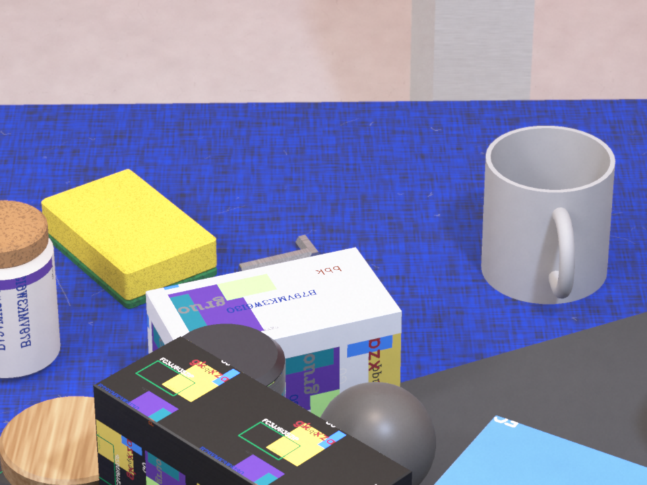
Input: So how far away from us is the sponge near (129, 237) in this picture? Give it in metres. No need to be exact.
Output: 1.6 meters
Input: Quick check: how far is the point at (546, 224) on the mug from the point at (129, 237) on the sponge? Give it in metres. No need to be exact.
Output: 0.3 meters
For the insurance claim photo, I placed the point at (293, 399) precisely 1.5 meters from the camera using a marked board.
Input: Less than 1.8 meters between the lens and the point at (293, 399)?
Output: Yes
